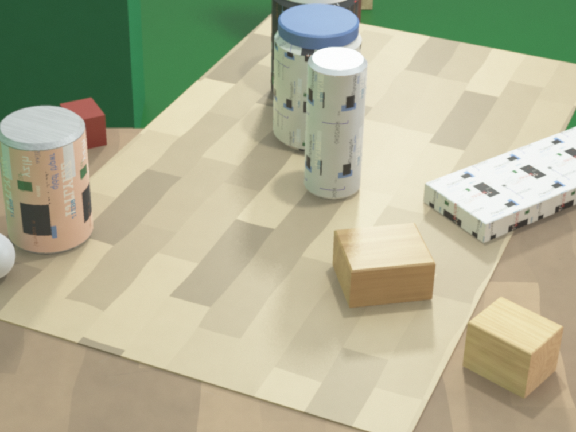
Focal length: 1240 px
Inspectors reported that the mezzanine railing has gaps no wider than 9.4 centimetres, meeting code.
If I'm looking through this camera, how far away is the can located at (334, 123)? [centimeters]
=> ~109.9 centimetres
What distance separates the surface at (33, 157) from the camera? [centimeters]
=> ~100.7 centimetres
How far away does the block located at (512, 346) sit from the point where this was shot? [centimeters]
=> ~90.8 centimetres
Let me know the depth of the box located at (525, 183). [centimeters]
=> ~113.8 centimetres
